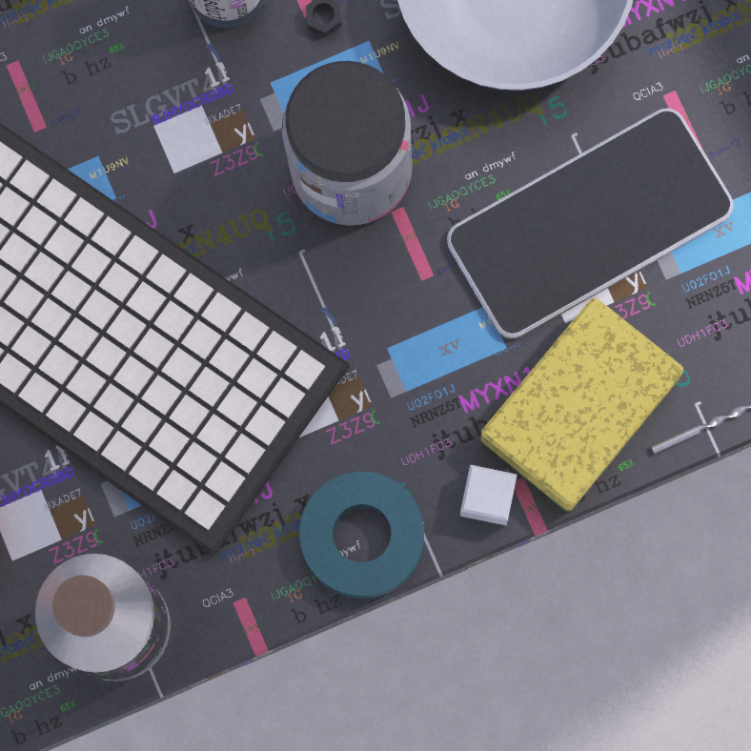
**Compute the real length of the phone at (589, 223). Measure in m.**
Around 0.15 m, longest side.

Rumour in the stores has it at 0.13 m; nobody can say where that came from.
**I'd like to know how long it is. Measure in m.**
Estimated 0.15 m.

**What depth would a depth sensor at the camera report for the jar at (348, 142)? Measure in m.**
Roughly 1.42 m.

